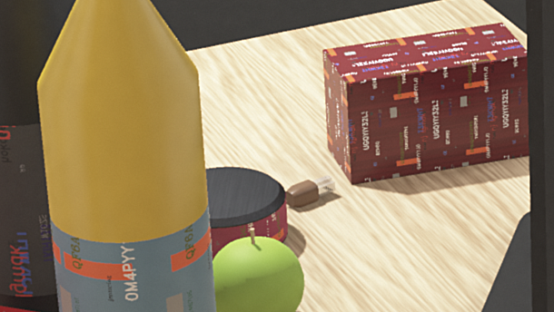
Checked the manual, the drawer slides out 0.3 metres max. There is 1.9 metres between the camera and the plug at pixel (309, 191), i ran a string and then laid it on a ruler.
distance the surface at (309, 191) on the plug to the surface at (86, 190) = 0.4 metres
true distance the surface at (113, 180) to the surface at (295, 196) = 0.4 metres
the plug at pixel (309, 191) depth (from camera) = 1.9 metres
